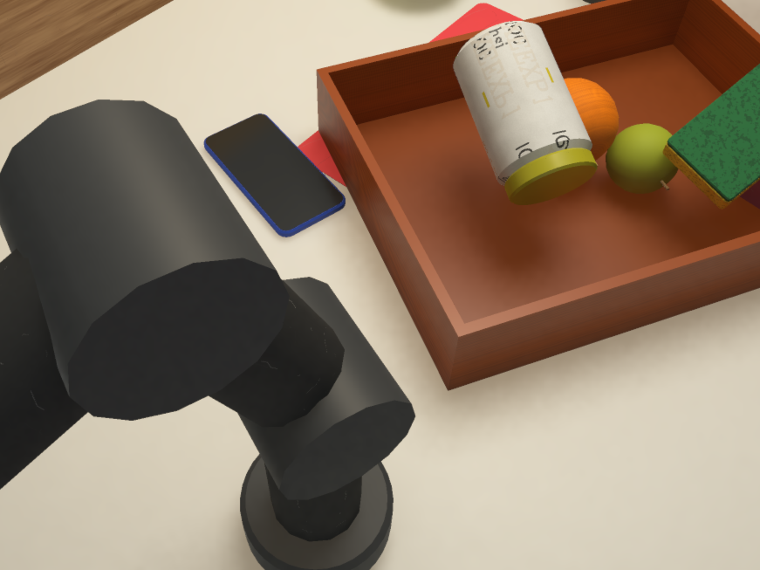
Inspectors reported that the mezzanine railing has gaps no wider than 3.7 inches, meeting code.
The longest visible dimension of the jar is 6 inches.
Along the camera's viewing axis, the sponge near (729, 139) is 26 inches out.
